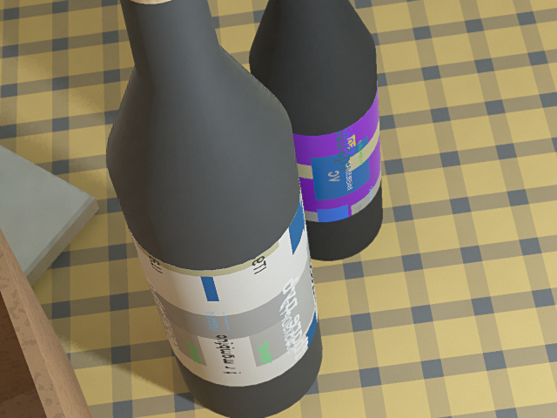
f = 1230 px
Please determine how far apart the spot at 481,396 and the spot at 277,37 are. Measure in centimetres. 21.4 centimeters
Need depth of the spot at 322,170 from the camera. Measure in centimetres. 60.5 centimeters
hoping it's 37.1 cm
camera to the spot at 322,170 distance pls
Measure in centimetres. 60.5 centimeters
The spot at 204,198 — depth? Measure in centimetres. 46.9 centimeters
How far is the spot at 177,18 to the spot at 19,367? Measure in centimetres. 27.3 centimeters
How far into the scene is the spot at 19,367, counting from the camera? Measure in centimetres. 62.6 centimeters
